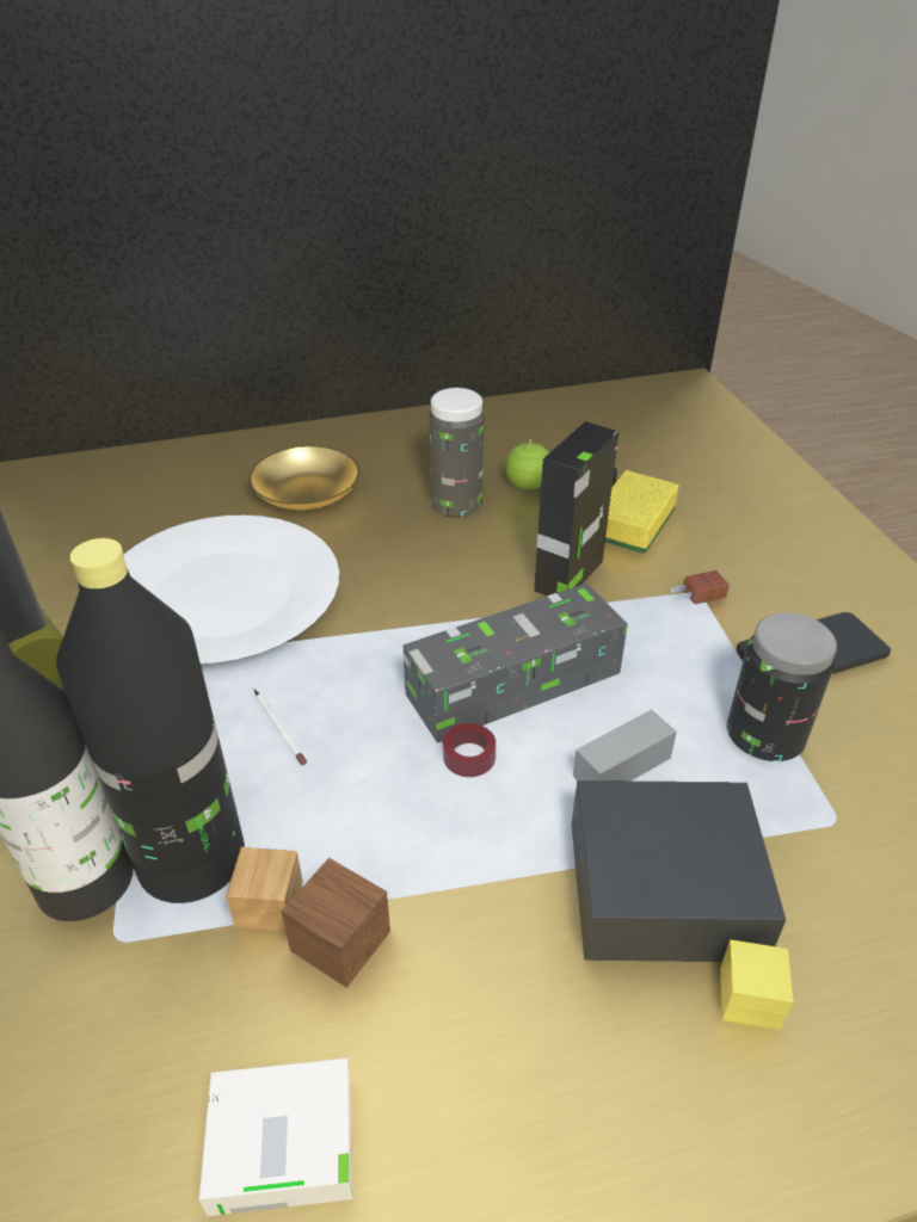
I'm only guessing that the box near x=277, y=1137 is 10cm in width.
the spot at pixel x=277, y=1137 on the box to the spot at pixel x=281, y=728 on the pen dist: 36.7cm
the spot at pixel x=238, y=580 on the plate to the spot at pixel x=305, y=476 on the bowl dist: 22.3cm
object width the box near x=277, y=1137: 9cm
